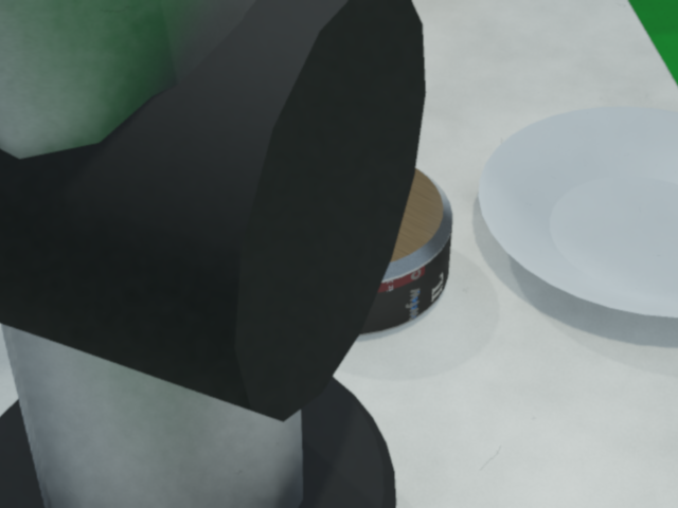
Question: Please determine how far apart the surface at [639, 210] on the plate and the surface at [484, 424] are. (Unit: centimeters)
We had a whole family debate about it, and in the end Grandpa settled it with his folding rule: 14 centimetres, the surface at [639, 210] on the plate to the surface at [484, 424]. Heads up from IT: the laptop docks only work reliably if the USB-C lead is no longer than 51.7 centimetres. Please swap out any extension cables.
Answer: Using the given value, 14 centimetres.

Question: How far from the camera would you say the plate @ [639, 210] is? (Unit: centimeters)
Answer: 52.7 centimetres from the camera.

